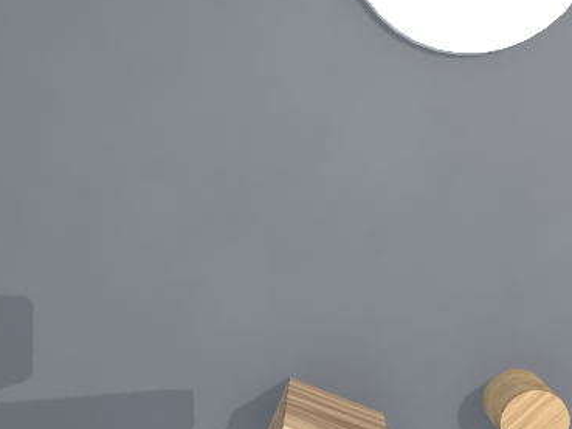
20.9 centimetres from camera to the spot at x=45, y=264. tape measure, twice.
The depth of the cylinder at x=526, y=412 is 18.3 centimetres.
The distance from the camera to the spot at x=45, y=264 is 20.9 centimetres.
